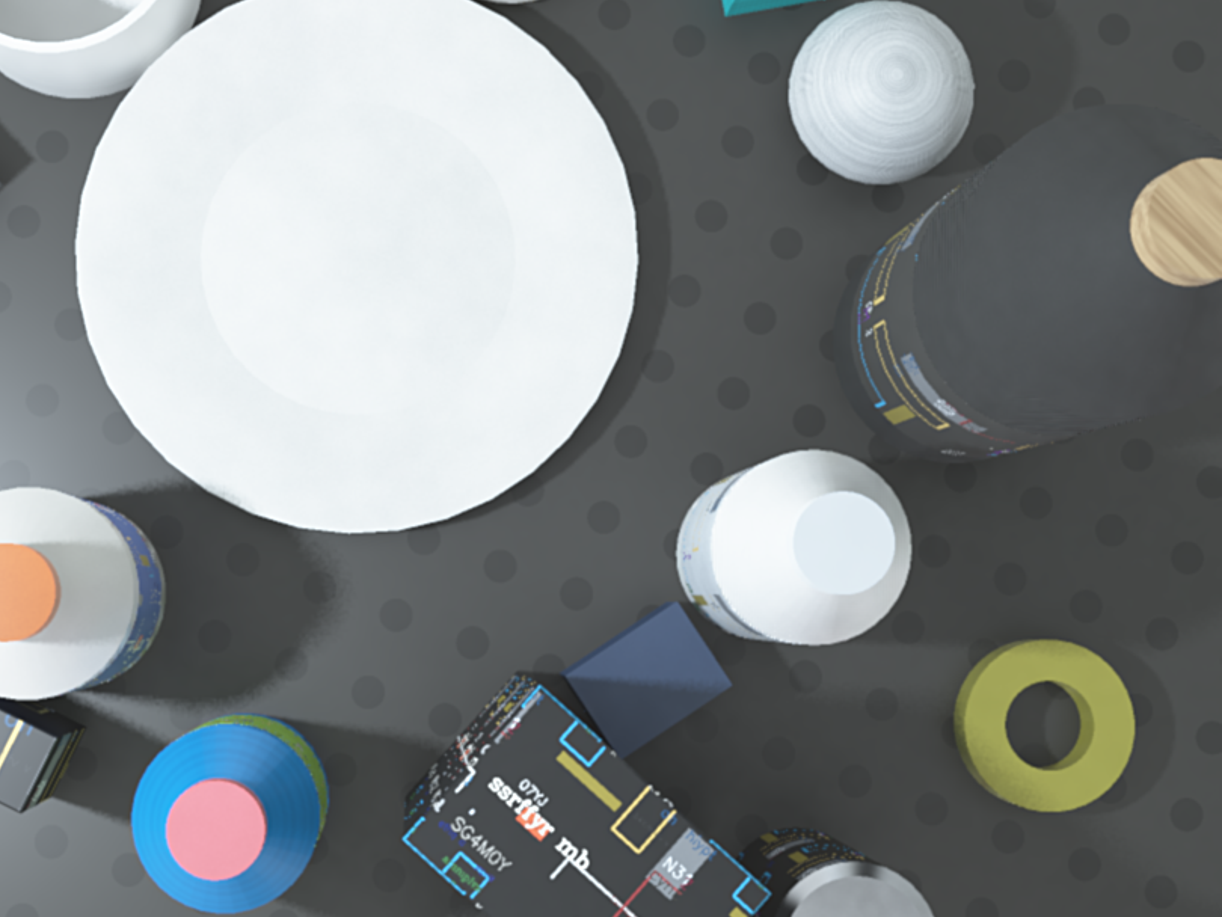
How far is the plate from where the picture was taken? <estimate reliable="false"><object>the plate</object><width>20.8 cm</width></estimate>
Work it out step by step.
Actual span ≈ 19.9 cm
Opposite edges: (108, 130), (606, 379)
Span in pixels = √((606 − 108)² + (379 − 130)²) = 557 px
Focal length ≈ 2620 px
Depth = focal length × actual span ÷ span in pixels = 2620 × 19.9 ÷ 557 = 93.6 cm
